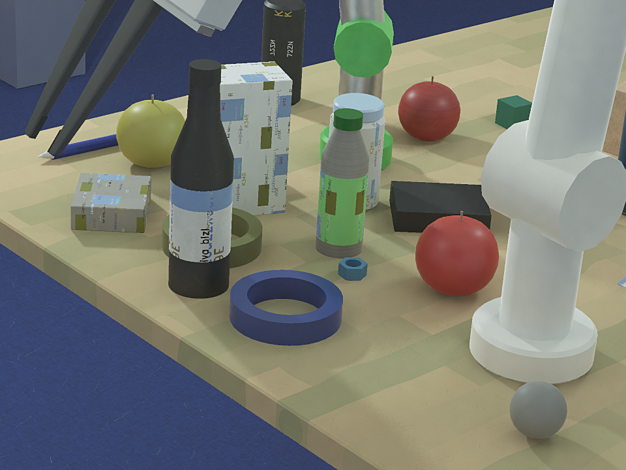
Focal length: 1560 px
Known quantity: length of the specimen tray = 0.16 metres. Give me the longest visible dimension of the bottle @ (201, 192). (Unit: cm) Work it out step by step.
Depth: about 148.5 cm
Endpoints: (198, 298), (205, 59)
Size in the image = sqrt((205 - 198)^2 + (298 - 59)^2) = 239 px
Actual size = depth * size in the image / focal length = 148.5 * 239 / 1560 = 22.8 cm
